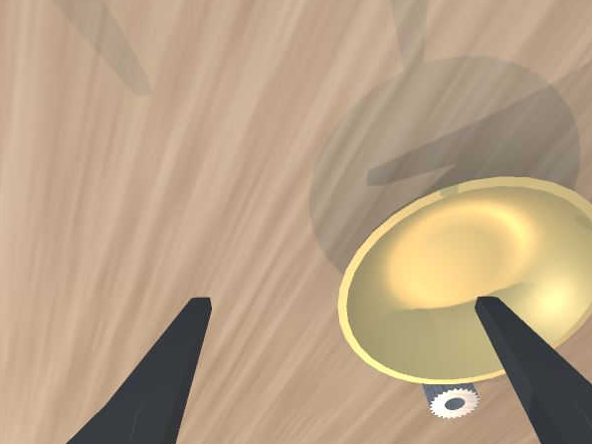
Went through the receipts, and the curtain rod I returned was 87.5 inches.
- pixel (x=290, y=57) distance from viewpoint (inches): 4.3
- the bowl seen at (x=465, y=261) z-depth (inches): 5.7
